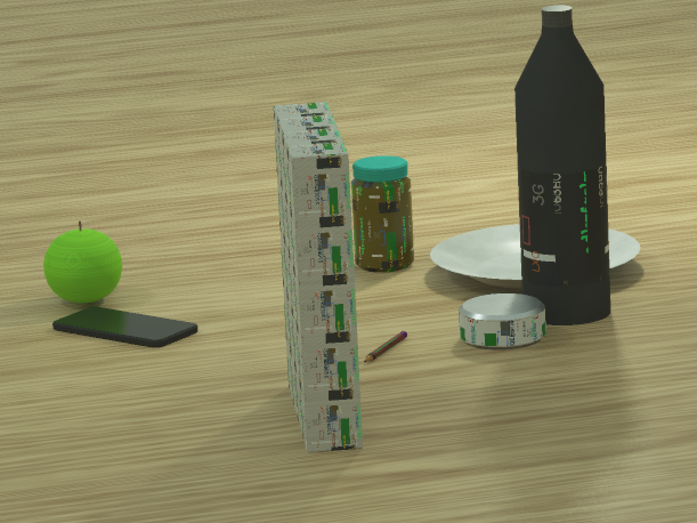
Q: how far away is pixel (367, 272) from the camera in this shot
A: About 4.18 meters.
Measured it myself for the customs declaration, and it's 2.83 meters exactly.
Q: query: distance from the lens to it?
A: According to the information above, 2.83 meters.
